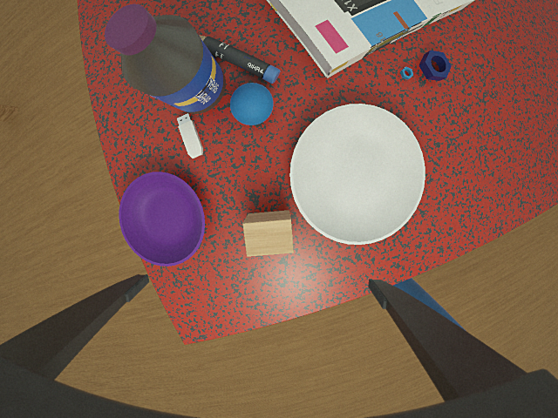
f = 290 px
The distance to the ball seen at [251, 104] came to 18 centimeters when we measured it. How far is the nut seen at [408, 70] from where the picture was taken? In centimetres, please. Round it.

20 centimeters

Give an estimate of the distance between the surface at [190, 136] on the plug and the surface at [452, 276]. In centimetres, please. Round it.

94 centimeters

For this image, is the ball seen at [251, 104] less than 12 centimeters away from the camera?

No

